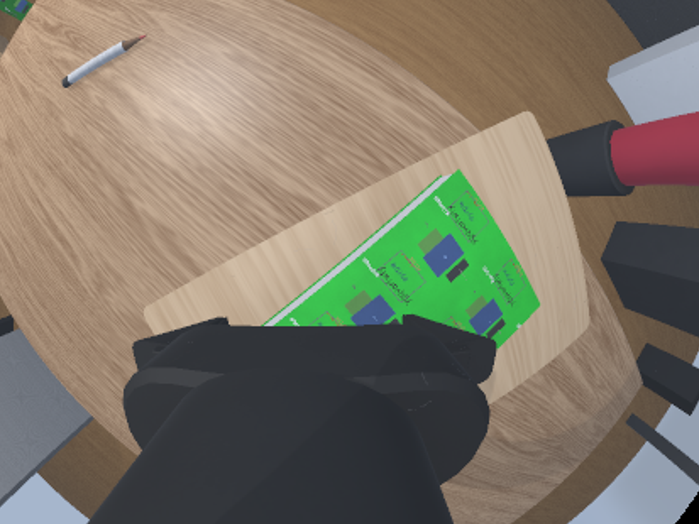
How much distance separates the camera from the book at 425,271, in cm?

I'd estimate 19.4 centimetres.

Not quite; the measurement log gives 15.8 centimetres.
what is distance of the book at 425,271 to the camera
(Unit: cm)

15.8 centimetres from the camera.

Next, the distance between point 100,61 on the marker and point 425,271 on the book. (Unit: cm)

Straight line: 31.1 centimetres.

